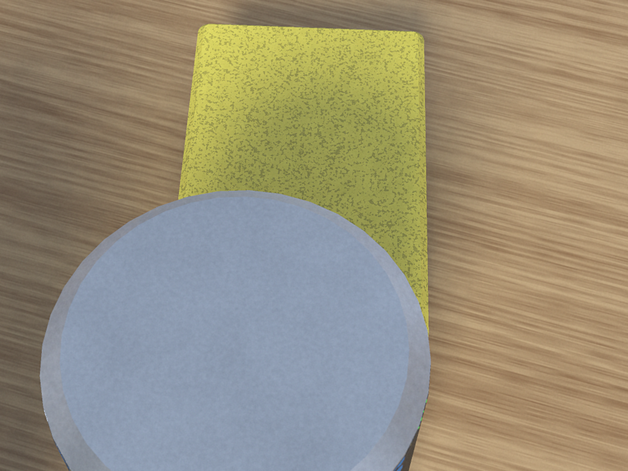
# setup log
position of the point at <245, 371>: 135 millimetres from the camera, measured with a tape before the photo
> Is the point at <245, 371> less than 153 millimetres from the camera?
Yes
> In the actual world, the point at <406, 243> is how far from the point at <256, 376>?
87 millimetres
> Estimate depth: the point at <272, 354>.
136 millimetres
